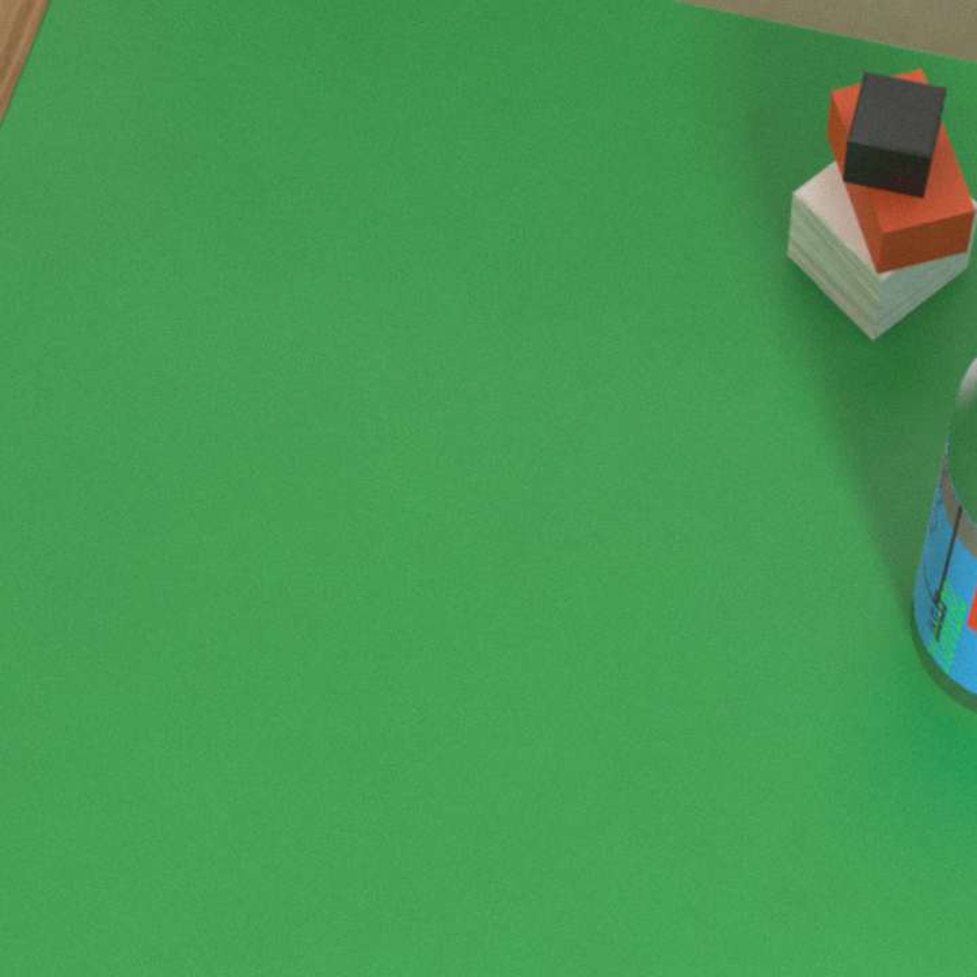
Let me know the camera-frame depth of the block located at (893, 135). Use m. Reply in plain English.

Its depth is about 0.854 m.

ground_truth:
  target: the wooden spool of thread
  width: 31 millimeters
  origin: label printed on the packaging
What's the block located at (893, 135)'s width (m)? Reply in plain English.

About 0.026 m across.

